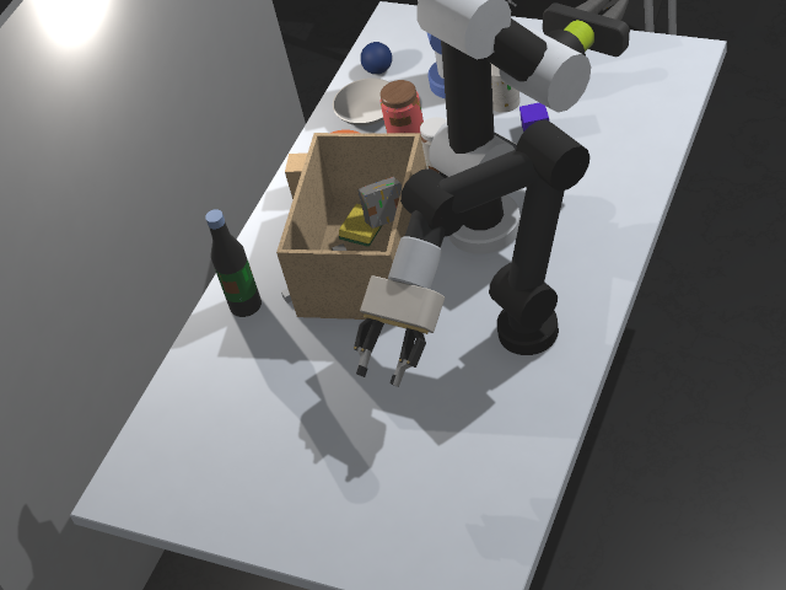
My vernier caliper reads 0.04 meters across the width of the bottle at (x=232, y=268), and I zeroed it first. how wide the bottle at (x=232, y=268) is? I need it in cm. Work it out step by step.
Actual size = 4.0 cm (from the question)
So the width is 4.0 cm.
